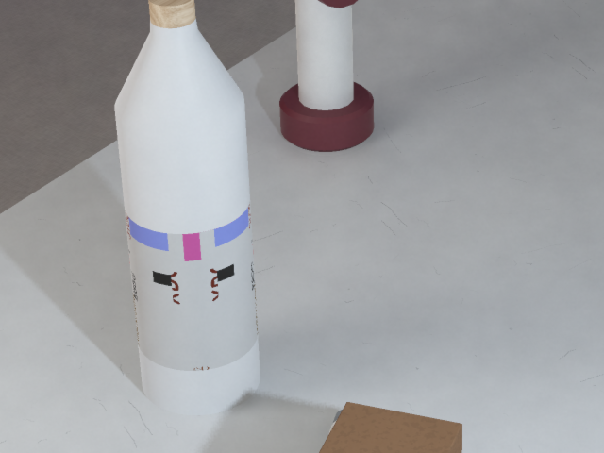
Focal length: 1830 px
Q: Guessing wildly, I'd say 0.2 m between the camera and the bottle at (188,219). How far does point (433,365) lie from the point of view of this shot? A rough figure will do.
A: Point (433,365) sits 1.4 m from the camera.
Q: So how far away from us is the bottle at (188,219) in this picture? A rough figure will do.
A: The camera sees the bottle at (188,219) at a depth of 1.2 m.
